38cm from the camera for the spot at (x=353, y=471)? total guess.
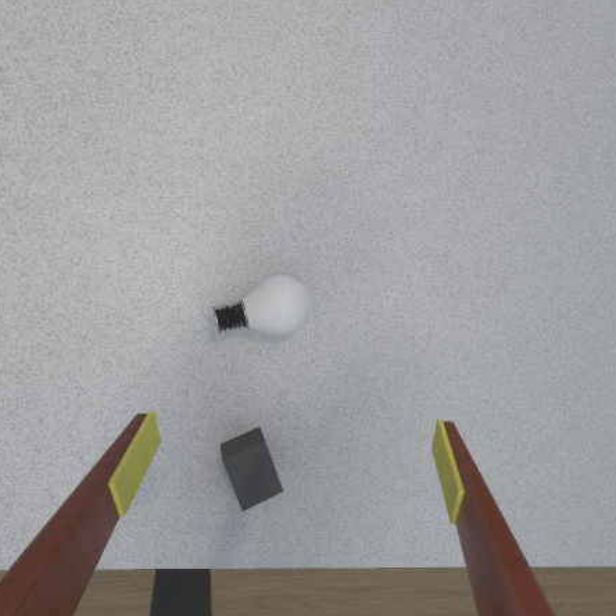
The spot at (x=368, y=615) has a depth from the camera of 154.5cm.
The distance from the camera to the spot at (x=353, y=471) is 43.9cm.
